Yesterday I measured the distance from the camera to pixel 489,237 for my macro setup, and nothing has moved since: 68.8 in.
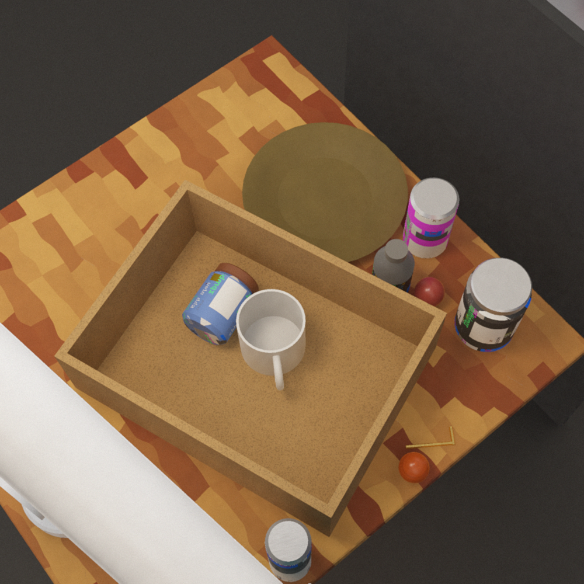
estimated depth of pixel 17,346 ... 22.9 in
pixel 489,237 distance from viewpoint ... 68.8 in
